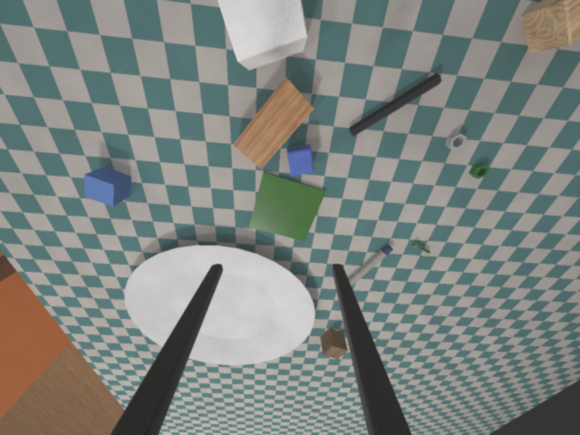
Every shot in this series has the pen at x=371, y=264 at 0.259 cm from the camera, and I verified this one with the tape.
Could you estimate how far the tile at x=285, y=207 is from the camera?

0.223 meters

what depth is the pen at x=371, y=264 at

That 0.259 cm doesn't fit this picture. I'd estimate 0.259 meters.

